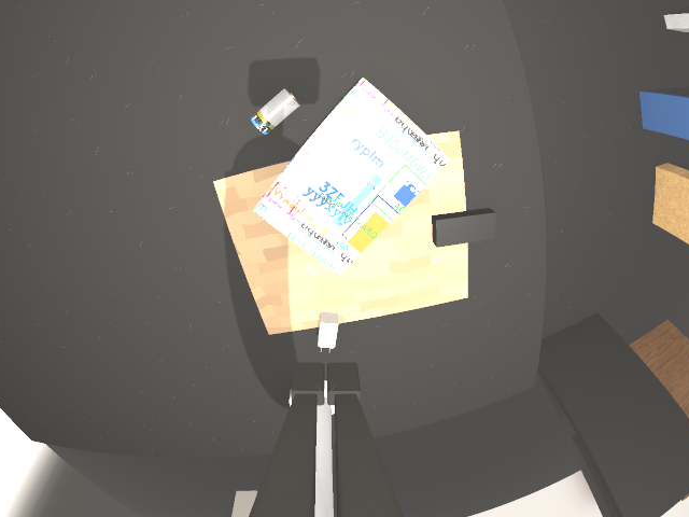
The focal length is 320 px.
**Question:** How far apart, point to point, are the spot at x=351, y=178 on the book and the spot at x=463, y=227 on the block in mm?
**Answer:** Roughly 152 mm.

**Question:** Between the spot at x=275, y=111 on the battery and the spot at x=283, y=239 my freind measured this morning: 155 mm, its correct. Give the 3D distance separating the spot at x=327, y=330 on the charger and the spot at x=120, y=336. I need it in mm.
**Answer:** It comes to 376 mm.

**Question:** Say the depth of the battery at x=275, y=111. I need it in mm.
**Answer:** 296 mm.

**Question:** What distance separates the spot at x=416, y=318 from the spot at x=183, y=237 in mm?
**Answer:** 341 mm

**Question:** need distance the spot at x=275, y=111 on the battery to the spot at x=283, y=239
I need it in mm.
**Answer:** The answer is 155 mm.

